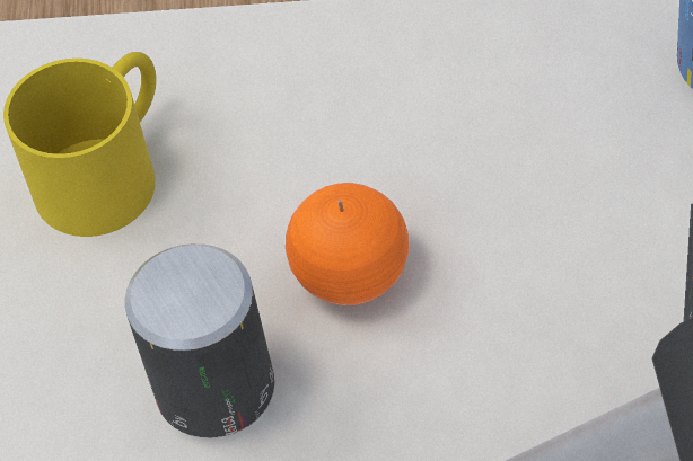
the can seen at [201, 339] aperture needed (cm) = 7.1
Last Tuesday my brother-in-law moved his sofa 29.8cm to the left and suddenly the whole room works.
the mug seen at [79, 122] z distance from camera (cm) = 139.3
